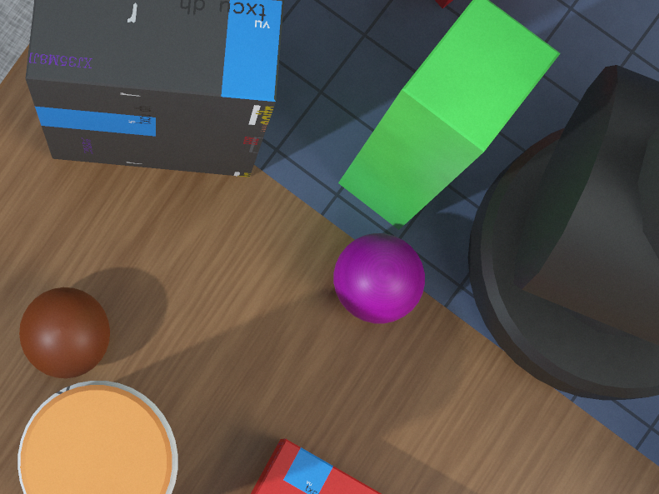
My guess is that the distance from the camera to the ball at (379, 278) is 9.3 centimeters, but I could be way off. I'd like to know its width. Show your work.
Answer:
Distance ≈ 66.4 cm
Opposite edges: (333, 278), (424, 278)
Size in pixels = 424 − 333 = 91 px
Focal length ≈ 1530 px
Physical size = distance × size in pixels ÷ focal length = 66.4 × 91 ÷ 1530 = 3.9 cm
